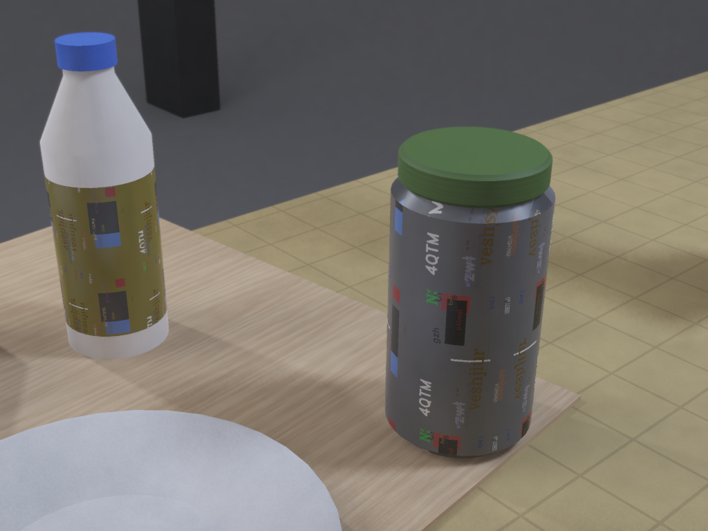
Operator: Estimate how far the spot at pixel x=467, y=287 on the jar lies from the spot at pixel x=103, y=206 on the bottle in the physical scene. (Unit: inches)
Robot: 8.1 inches
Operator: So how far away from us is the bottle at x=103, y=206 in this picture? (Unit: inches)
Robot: 19.8 inches
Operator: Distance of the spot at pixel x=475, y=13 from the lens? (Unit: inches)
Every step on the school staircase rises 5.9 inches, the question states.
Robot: 172 inches
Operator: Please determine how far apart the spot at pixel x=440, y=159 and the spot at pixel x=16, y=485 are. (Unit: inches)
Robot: 9.3 inches
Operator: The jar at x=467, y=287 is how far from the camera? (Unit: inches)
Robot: 16.4 inches
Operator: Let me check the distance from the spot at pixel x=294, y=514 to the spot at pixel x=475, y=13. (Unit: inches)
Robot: 165.3 inches
